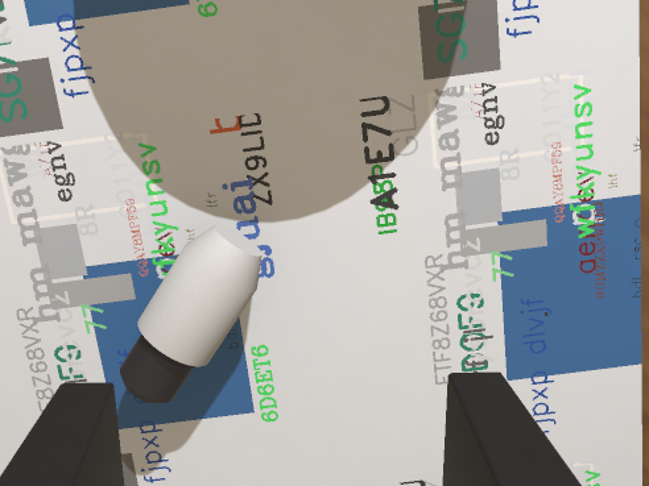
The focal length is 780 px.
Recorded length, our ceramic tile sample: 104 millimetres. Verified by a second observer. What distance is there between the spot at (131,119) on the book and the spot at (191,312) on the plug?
44 millimetres.

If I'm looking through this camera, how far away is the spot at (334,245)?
176 millimetres.

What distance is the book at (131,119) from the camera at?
166 millimetres.

